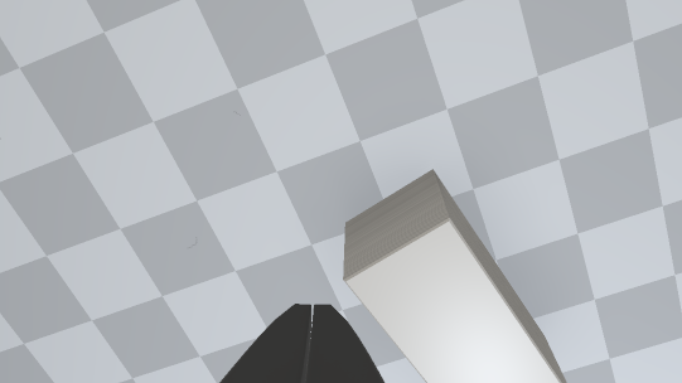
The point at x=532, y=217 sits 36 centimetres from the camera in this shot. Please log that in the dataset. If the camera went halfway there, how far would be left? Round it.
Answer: 18 centimetres
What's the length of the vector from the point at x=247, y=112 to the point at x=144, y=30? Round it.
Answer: 7 centimetres
